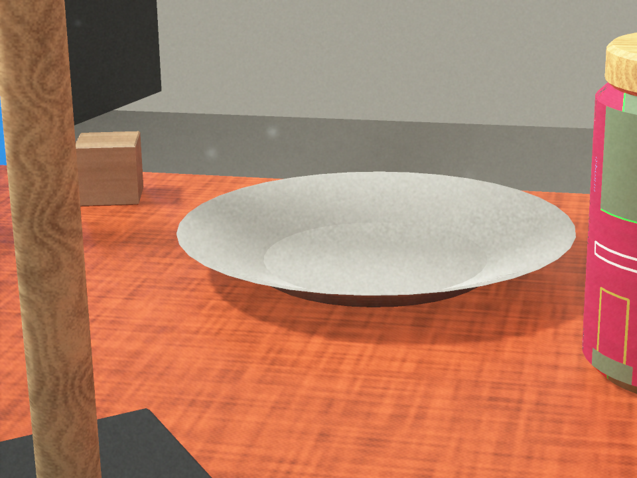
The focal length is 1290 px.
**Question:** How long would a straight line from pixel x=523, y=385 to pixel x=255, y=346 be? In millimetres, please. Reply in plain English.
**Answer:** The distance from pixel x=523, y=385 to pixel x=255, y=346 is 113mm.

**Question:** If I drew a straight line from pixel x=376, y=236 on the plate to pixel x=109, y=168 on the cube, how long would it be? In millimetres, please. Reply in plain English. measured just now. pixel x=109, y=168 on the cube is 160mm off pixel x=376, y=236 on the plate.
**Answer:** Measured in 3D, the distance from pixel x=376, y=236 on the plate to pixel x=109, y=168 on the cube is 160mm.

